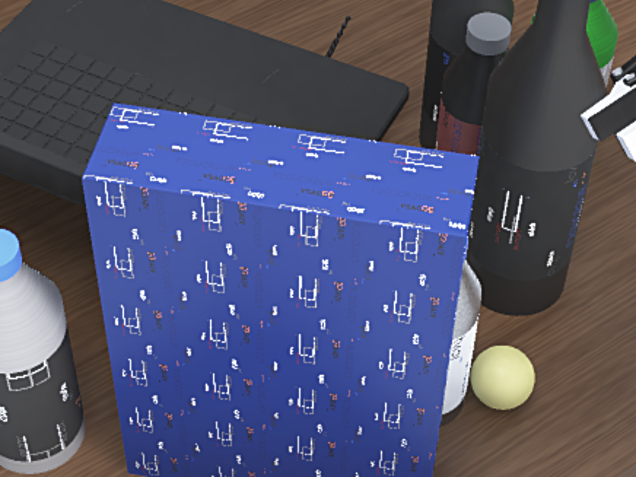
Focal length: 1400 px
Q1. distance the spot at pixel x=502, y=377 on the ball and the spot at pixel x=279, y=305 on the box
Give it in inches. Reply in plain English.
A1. It comes to 9.1 inches.

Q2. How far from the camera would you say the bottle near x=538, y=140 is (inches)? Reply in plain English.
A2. The camera is 34.4 inches from the bottle near x=538, y=140.

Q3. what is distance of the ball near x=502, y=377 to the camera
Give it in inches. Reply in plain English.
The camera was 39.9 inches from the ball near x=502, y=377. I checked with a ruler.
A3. From what you told me, 39.9 inches.

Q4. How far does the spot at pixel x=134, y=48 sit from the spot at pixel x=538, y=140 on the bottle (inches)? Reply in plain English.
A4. 18.5 inches

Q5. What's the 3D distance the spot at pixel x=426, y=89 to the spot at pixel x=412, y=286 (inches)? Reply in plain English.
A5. It comes to 16.4 inches.

